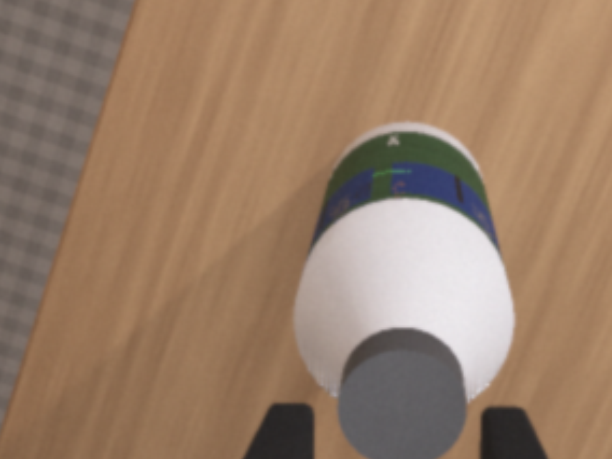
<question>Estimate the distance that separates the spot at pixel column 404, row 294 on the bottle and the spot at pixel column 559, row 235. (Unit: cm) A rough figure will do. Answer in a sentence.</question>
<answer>As the crow flies, the spot at pixel column 404, row 294 on the bottle to the spot at pixel column 559, row 235 is 16 centimetres.</answer>
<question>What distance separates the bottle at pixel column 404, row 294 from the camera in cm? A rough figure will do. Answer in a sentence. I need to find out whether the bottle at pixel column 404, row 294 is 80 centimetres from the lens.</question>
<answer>The distance from the camera to the bottle at pixel column 404, row 294 is 27 centimetres.</answer>
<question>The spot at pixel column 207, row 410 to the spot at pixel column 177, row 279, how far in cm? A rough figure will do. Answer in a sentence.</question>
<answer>The spot at pixel column 207, row 410 and the spot at pixel column 177, row 279 are 6 centimetres apart.</answer>
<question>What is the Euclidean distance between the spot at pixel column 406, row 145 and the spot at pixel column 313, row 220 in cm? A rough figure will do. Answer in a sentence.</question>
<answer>The direct distance between the spot at pixel column 406, row 145 and the spot at pixel column 313, row 220 works out to 6 centimetres.</answer>
